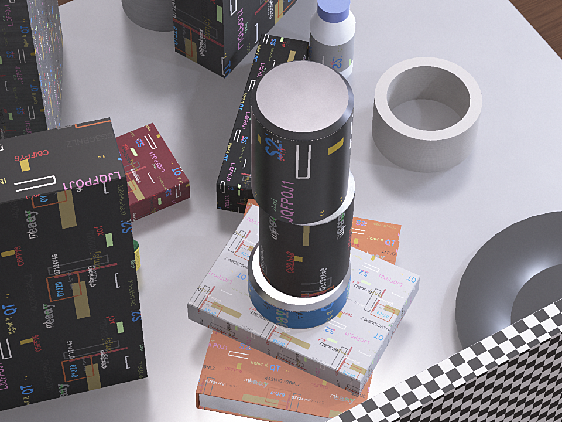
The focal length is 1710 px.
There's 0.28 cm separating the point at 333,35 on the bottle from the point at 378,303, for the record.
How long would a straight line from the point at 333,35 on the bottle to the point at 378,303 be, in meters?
About 0.28m, going by the photo. Is 0.28 cm a typo?
